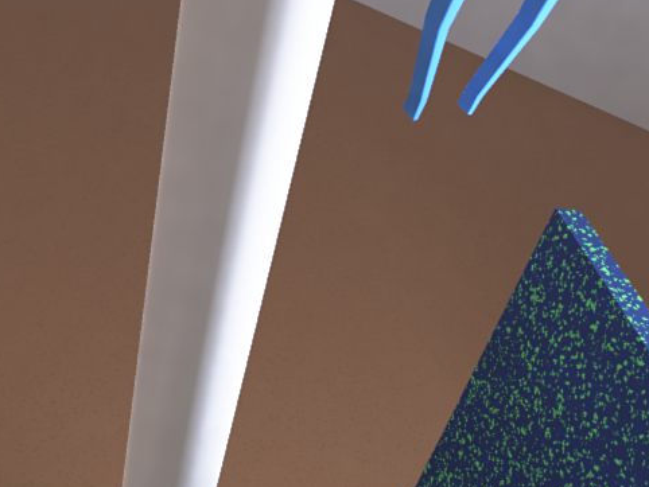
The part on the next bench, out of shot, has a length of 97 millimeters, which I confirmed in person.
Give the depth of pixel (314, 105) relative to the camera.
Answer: 2780 millimeters
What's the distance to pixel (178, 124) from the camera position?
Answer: 318 millimeters
